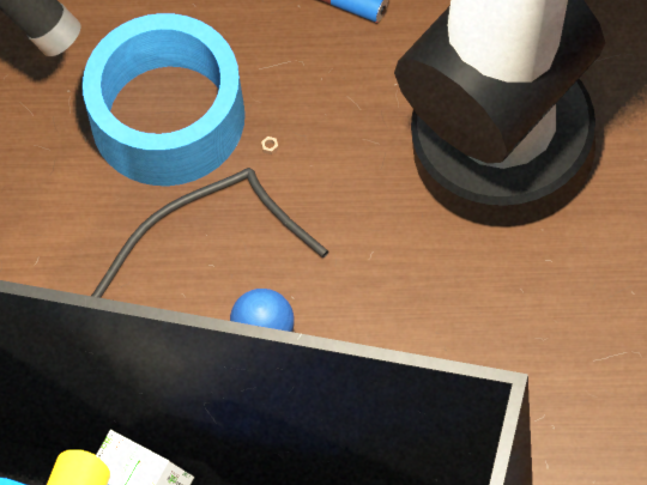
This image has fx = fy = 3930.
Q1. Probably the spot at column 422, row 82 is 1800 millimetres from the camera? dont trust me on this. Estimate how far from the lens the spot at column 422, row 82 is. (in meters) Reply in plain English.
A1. 2.36 m from the camera.

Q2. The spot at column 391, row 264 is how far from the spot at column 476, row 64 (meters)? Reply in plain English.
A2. Roughly 0.18 m in a straight line.

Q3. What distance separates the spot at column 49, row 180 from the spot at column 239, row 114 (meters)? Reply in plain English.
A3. Around 0.13 m.

